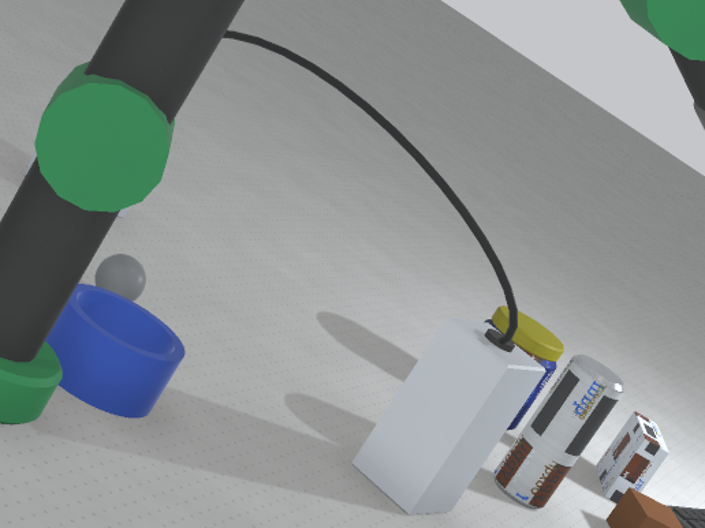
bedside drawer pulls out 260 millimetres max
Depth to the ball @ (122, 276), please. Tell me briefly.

The camera is 1283 millimetres from the ball @ (122, 276).

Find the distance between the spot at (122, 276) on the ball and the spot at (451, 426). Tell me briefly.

My estimate is 279 millimetres.

